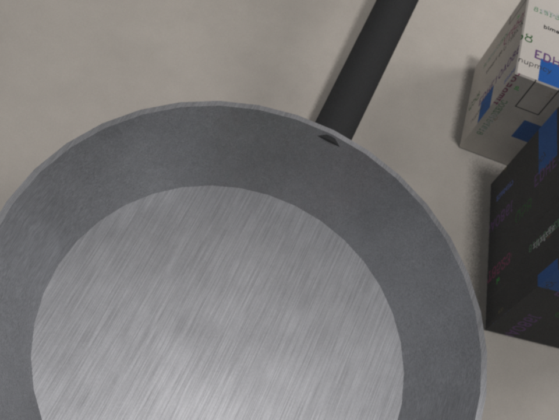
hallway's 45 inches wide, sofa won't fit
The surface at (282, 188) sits 18.9 inches from the camera.
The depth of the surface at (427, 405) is 17 inches.
